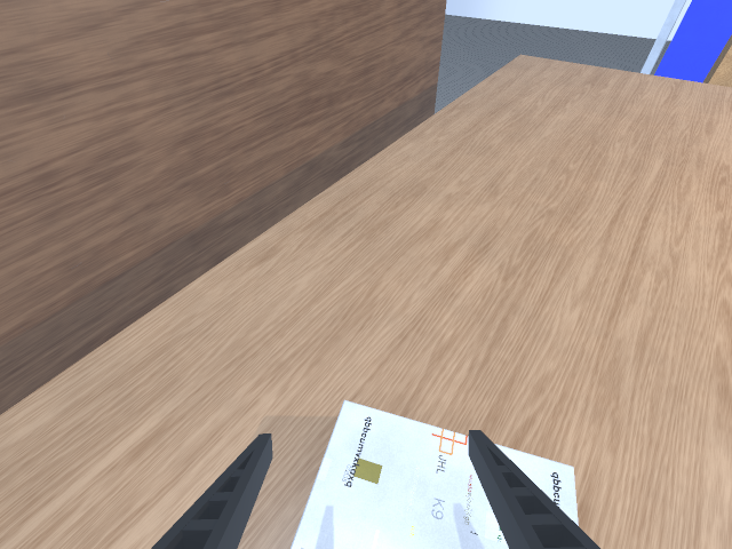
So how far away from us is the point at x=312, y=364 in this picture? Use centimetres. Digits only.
28.5

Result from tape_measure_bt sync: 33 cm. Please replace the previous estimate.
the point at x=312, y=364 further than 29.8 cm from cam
yes

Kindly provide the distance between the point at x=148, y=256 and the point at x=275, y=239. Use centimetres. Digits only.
30.1

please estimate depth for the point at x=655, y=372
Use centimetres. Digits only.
31.6

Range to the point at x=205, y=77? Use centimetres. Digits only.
56.1

